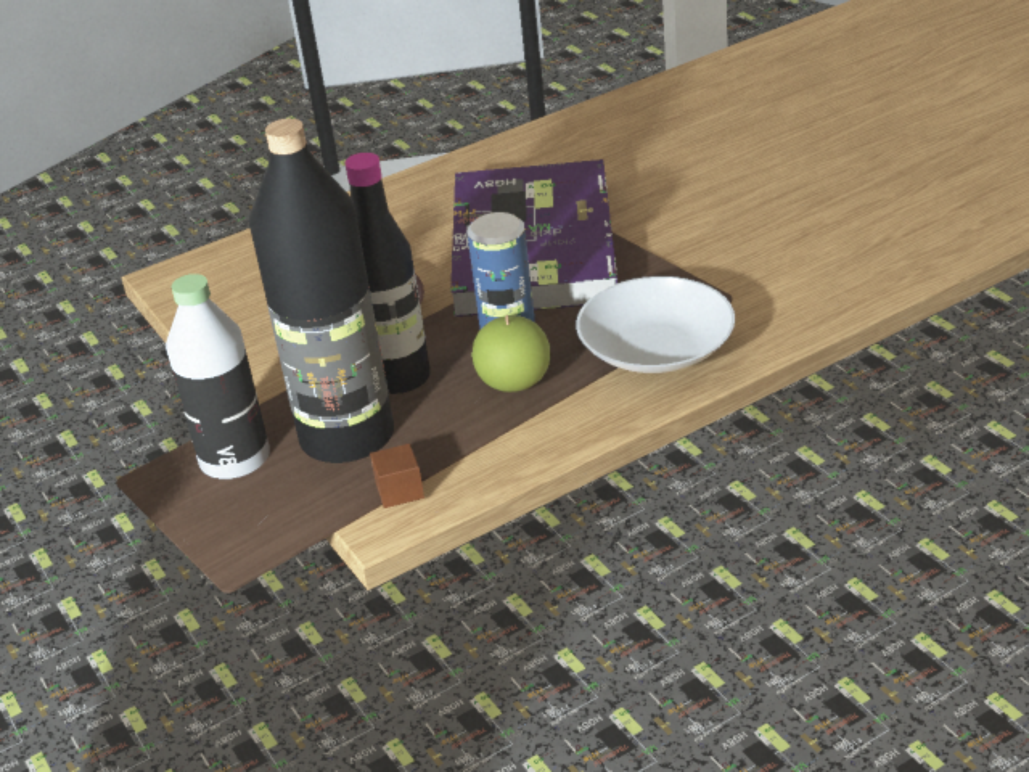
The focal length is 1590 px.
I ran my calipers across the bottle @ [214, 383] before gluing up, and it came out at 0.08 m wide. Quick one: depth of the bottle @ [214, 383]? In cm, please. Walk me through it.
True size = 8.0 cm (from the question)
Endpoints: (177, 384), (248, 366)
Apparent size = √((248 − 177)² + (384 − 366)²) = 73 px
Distance from the camera = focal length × true size ÷ apparent size = 1590 × 8.0 ÷ 73 = 174.2 cm
